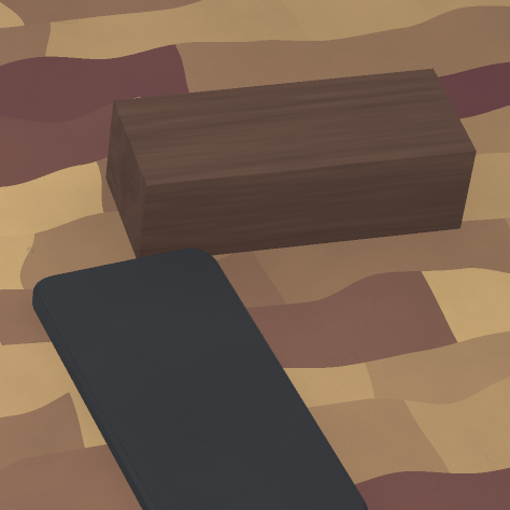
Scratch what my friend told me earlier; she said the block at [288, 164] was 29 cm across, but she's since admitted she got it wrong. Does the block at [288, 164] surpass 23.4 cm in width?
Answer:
No
